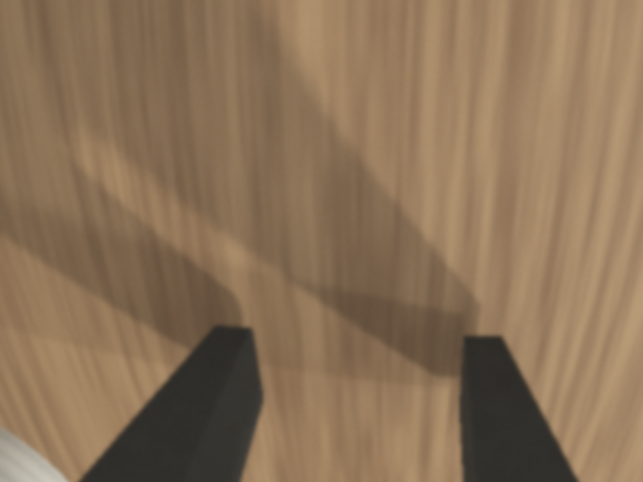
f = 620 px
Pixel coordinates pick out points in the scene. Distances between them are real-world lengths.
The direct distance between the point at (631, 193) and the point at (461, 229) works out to 1 inch.
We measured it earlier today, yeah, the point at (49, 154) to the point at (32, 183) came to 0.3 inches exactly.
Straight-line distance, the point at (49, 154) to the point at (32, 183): 0.3 inches.
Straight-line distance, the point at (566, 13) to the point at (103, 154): 2.9 inches.
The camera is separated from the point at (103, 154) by 3.7 inches.
